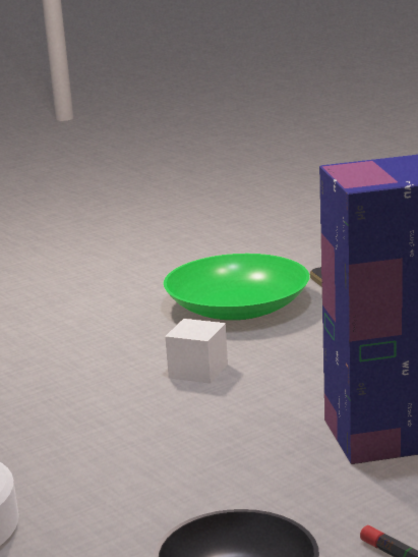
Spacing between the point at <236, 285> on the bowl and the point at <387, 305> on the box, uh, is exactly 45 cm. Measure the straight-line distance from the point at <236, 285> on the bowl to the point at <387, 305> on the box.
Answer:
45 cm
